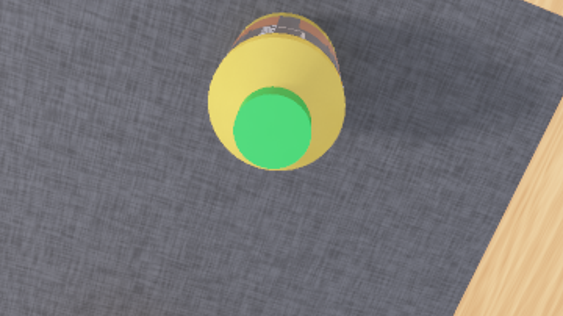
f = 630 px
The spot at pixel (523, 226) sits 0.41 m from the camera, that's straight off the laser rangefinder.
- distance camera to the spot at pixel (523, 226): 0.41 m.
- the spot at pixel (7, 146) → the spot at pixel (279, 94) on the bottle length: 0.225 m.
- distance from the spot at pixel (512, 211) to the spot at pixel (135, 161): 0.245 m.
